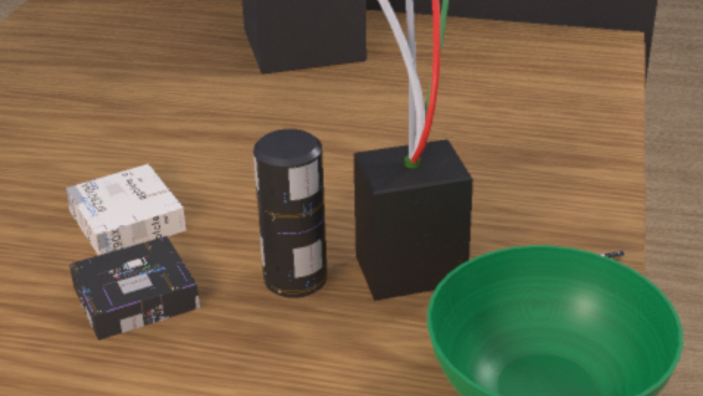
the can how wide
Roughly 50mm
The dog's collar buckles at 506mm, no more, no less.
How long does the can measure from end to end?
Roughly 138mm
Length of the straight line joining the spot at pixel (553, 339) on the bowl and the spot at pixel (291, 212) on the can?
Roughly 224mm
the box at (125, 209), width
Roughly 84mm
